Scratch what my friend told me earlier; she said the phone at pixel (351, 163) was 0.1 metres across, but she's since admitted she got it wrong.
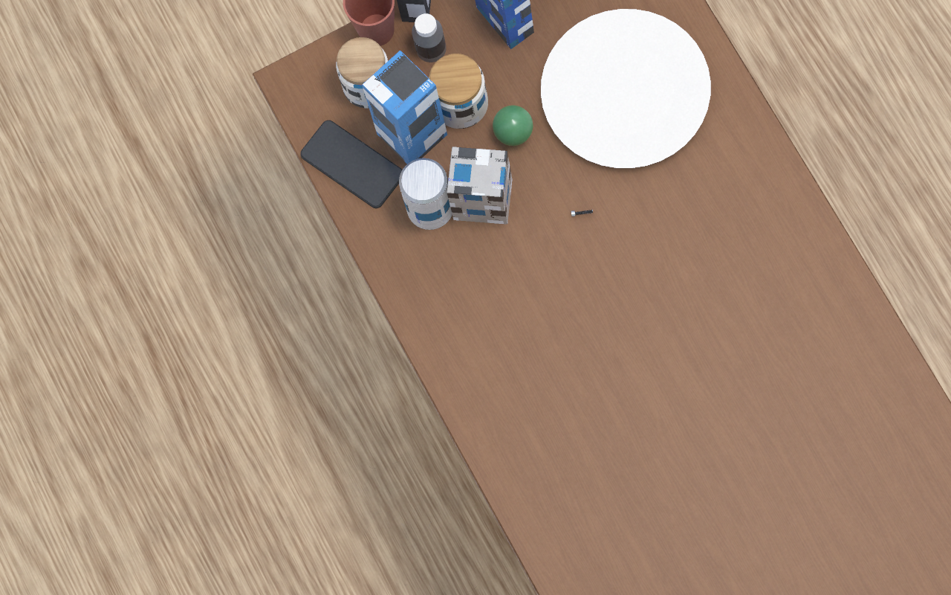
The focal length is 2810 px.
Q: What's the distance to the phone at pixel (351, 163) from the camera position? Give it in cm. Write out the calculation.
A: Real span: about 6.7 cm
Opposite edges: (338, 183), (365, 144)
Apparent span = sqrt((365 - 338)^2 + (183 - 144)^2) = 47 px
Depth = focal length * real span / apparent span = 2810 * 6.7 / 47 = 400.6 cm
